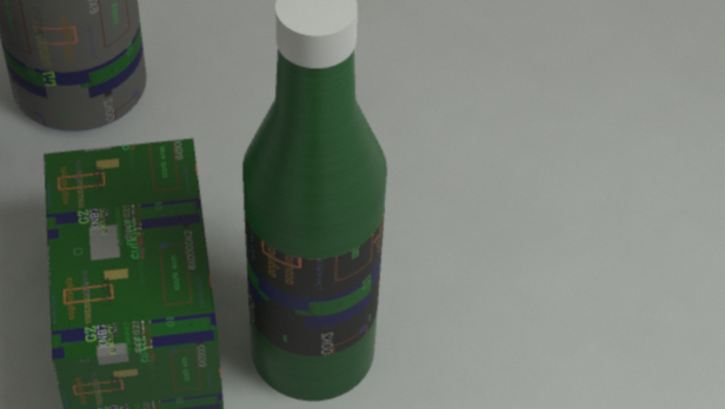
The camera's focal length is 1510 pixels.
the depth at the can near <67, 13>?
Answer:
0.737m
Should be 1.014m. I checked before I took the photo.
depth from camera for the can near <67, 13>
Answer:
1.014m
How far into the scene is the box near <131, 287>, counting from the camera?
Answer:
0.924m
